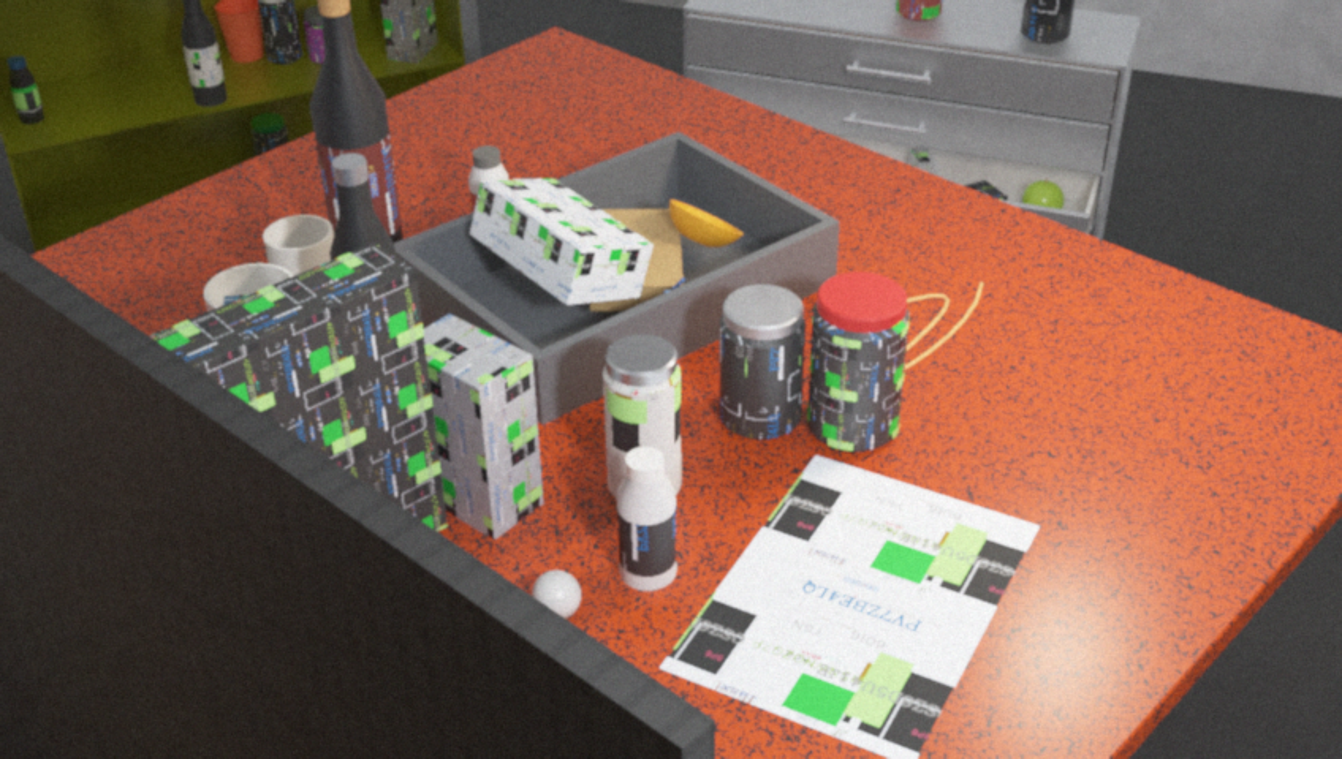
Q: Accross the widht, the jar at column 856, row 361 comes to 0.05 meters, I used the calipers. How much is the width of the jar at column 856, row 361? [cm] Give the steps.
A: Actual span ≈ 5.0 cm (as stated)
Answer: 5.0 cm
